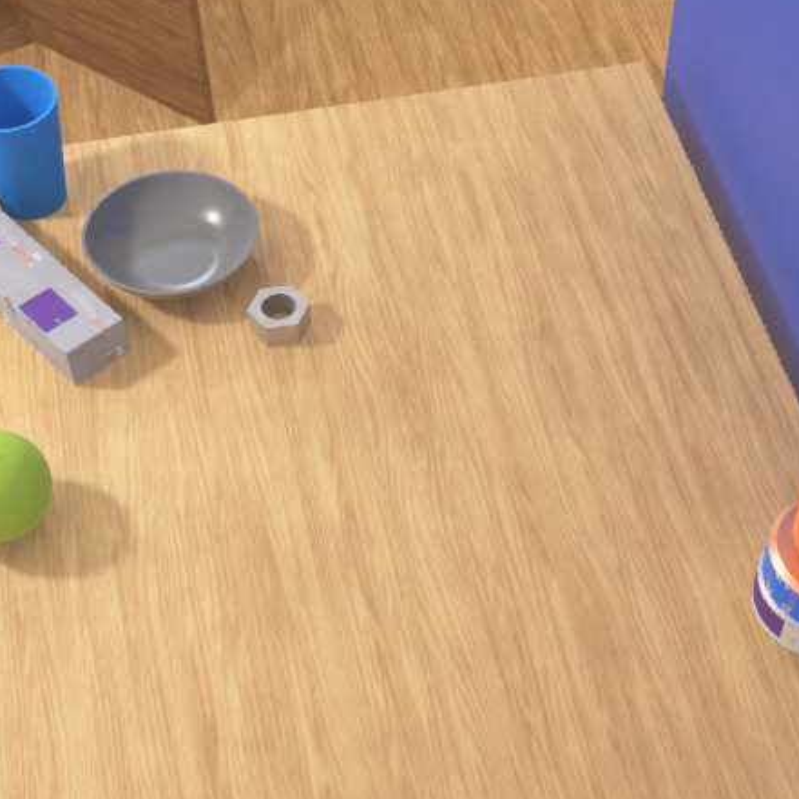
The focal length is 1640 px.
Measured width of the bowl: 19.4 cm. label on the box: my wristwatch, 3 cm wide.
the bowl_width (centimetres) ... 19.4
